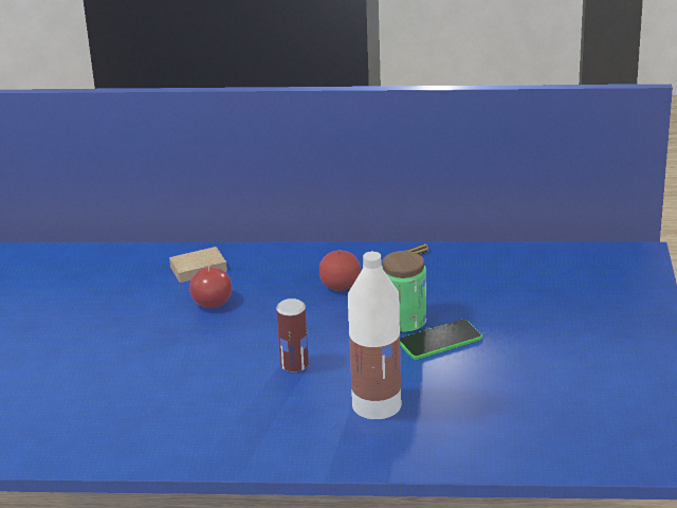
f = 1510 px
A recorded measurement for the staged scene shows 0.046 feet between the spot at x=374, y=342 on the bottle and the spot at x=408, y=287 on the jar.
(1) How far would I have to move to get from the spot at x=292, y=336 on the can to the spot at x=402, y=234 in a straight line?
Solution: Approx. 2.2 feet
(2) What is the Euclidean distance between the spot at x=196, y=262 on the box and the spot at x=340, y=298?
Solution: Approx. 1 foot
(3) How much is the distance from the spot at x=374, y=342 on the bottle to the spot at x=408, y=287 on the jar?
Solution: That 0.046 feet doesn't fit this picture. I'd estimate 0.9 feet.
